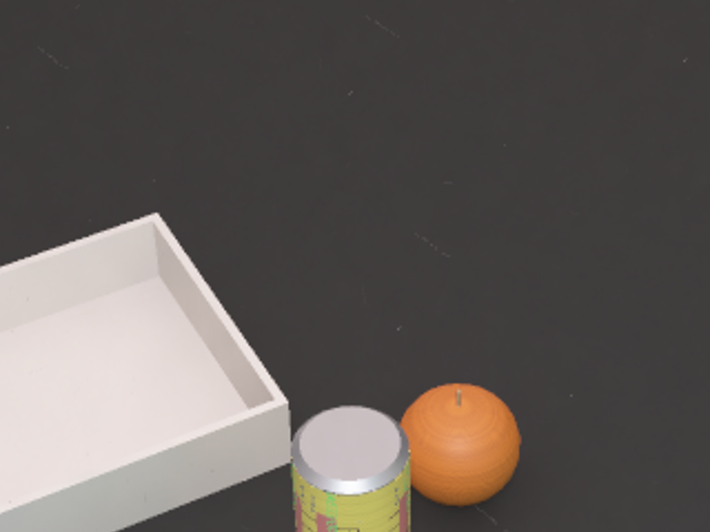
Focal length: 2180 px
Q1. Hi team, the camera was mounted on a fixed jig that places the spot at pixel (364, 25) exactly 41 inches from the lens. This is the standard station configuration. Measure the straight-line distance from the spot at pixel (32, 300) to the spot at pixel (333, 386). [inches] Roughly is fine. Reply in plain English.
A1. A string stretched from the spot at pixel (32, 300) to the spot at pixel (333, 386) would measure 5 inches.

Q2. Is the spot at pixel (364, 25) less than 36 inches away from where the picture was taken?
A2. no

